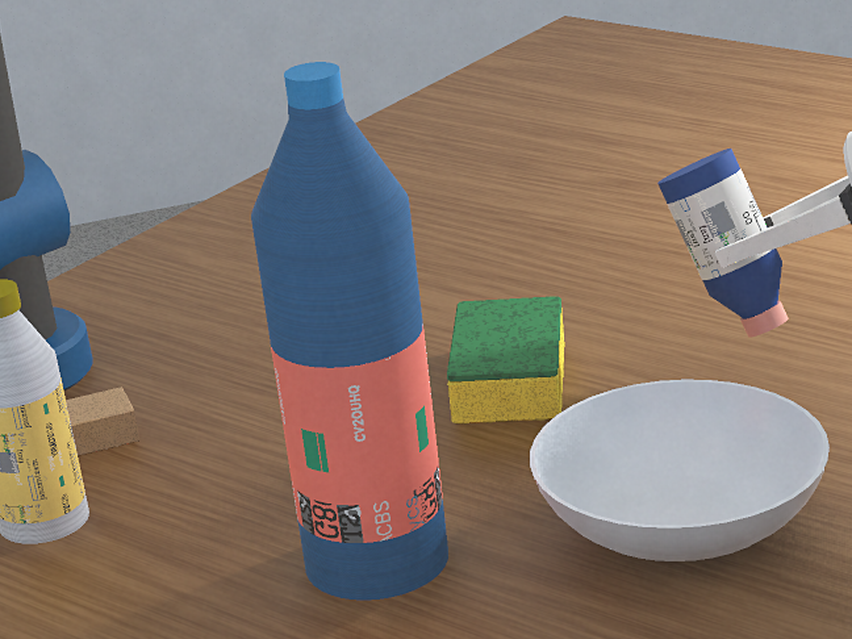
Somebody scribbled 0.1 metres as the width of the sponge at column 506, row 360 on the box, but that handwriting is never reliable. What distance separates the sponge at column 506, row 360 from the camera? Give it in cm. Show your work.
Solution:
Actual size ≈ 7.7 cm
Opposite edges: (449, 363), (563, 357)
Size in the image = √((563 - 449)² + (363 - 357)²) = 114 px
Focal length ≈ 2070 px
Depth = focal length × actual size / size in the image = 2070 × 7.7 / 114 = 139.8 cm
